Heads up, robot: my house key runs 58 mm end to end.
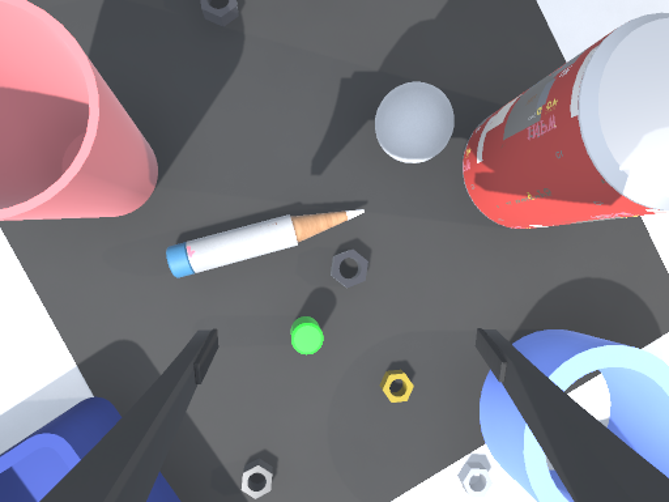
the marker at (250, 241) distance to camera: 226 mm
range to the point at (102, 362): 233 mm
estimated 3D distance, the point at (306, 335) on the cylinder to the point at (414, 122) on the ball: 122 mm
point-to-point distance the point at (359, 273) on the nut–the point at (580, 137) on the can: 126 mm
